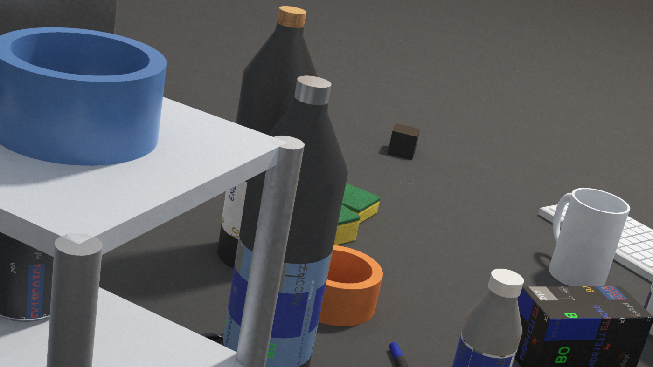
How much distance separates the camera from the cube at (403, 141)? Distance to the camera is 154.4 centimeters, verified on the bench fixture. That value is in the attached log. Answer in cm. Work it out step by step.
Depth = 154.4 cm (given)
Answer: 154.4 cm
